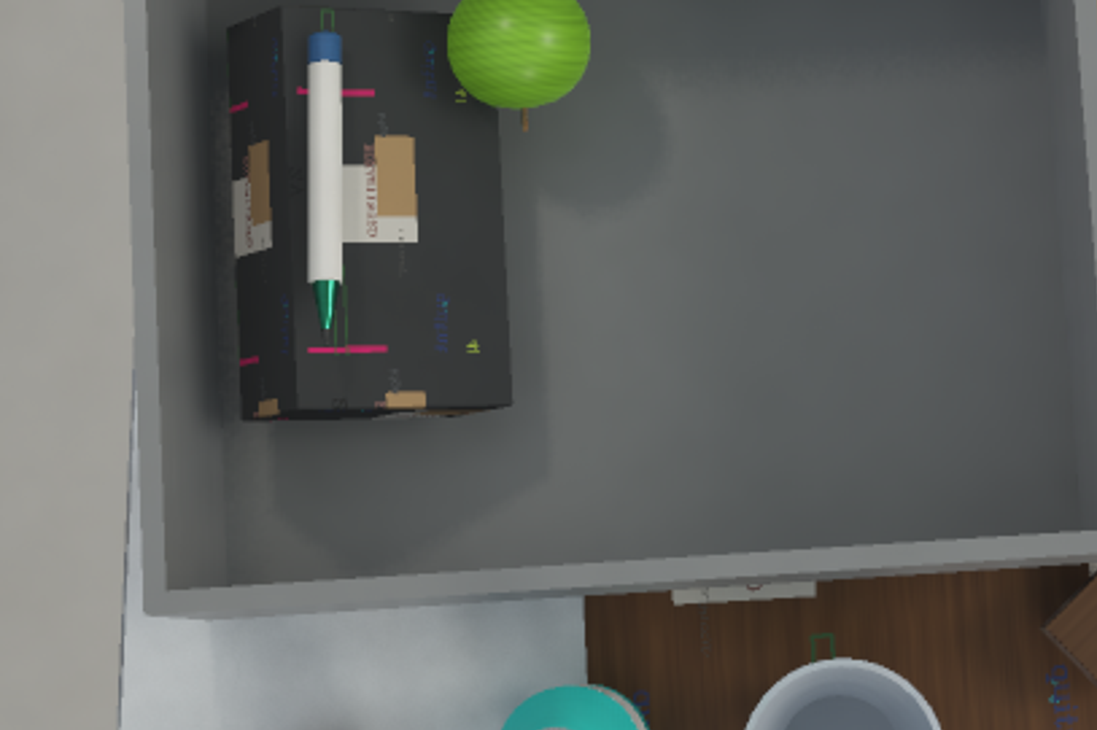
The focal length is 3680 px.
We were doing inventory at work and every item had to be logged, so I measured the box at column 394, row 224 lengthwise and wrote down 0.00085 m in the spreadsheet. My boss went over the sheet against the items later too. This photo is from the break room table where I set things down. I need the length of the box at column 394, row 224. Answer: That 0.00085 m doesn't fit this picture. I'd estimate 0.18 m.
